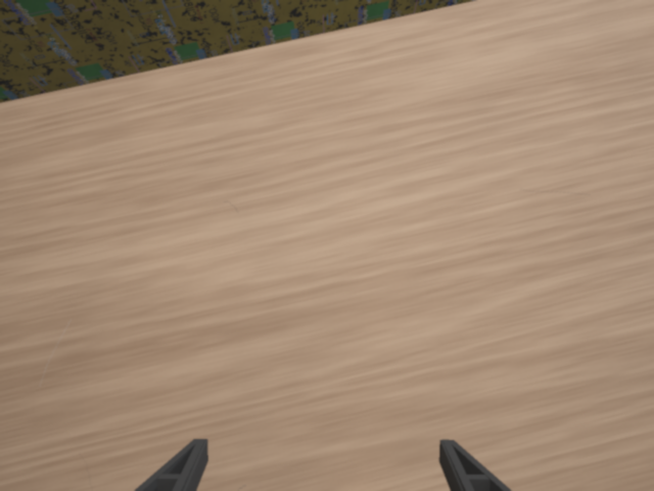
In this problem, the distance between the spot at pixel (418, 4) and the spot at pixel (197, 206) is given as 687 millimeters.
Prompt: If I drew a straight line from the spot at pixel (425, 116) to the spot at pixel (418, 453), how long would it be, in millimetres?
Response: 180

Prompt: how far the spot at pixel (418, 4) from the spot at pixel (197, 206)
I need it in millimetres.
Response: 687

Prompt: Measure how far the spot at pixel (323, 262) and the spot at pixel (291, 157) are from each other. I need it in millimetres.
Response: 63

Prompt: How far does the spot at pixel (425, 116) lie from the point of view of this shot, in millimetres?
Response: 289

